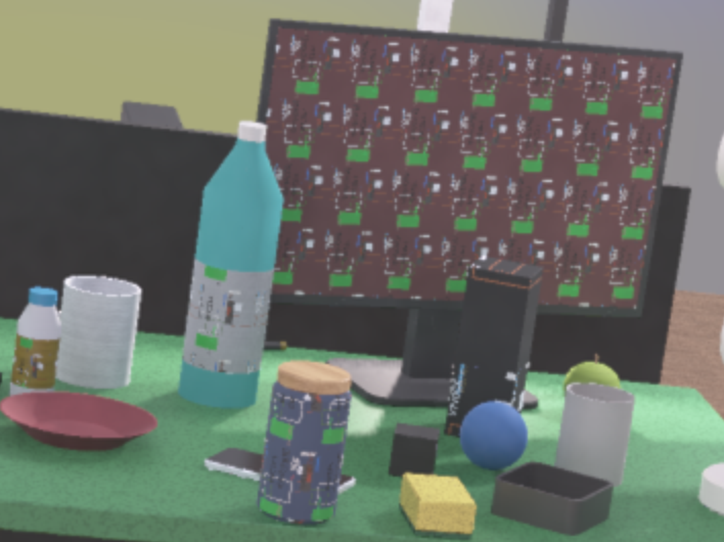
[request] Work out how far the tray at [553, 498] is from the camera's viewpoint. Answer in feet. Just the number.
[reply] 10.1
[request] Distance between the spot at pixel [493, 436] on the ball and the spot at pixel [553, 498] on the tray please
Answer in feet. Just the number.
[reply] 0.6
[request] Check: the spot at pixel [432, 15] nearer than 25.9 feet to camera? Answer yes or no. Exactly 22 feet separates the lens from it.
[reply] Yes.
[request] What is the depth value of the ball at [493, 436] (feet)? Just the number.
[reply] 10.9
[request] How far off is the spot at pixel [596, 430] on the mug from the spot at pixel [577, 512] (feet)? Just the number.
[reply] 0.6
